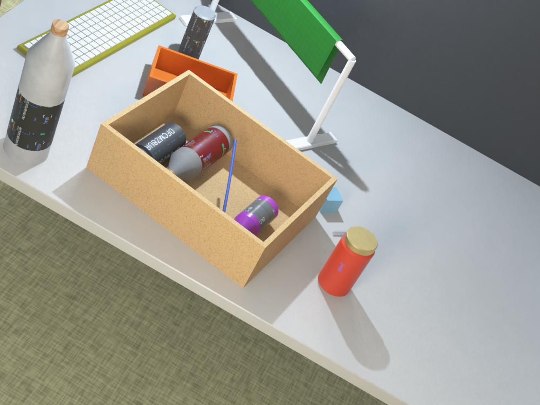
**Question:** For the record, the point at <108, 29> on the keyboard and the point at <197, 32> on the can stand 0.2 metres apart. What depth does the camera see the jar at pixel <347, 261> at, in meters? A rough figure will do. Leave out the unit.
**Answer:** 1.8

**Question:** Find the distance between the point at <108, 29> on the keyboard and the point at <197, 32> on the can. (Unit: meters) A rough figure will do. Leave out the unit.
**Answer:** 0.2

